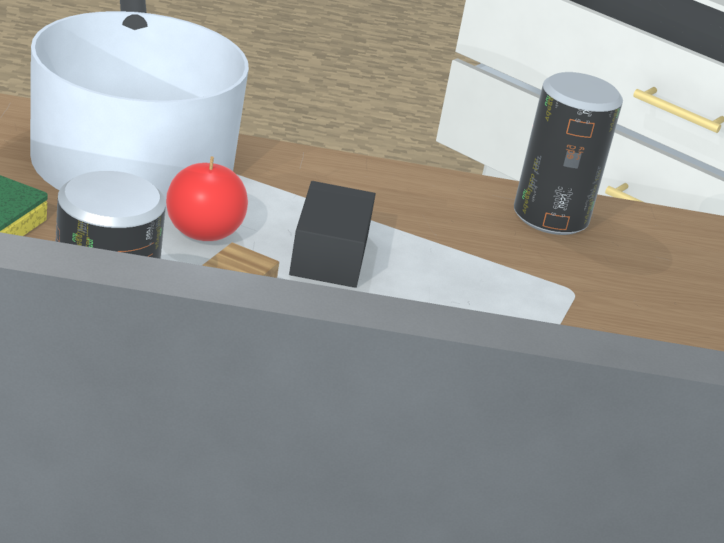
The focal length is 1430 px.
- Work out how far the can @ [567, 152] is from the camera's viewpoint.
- 114.5 centimetres
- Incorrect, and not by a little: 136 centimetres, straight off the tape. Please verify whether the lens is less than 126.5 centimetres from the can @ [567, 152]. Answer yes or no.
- no
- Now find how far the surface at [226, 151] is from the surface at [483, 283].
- 27.5 centimetres
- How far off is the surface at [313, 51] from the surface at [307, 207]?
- 256.7 centimetres
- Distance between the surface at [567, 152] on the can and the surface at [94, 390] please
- 87.8 centimetres
